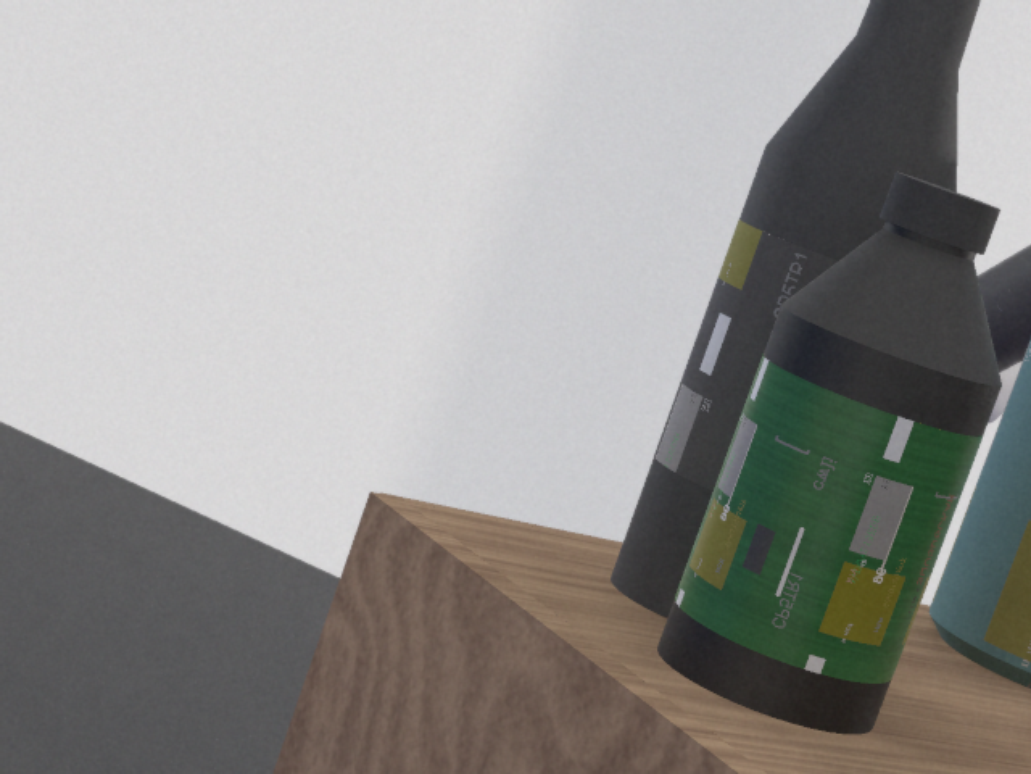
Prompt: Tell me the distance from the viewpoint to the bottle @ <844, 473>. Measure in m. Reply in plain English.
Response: The range from the camera to the bottle @ <844, 473> is 0.67 metres.

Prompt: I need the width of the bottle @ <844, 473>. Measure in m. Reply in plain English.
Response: For the bottle @ <844, 473>, the width is 0.063 metres.

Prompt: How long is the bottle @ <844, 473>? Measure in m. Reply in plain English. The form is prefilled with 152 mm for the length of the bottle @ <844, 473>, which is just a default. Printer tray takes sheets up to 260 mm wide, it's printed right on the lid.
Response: The span of the bottle @ <844, 473> along its longest direction is 0.146 metres.

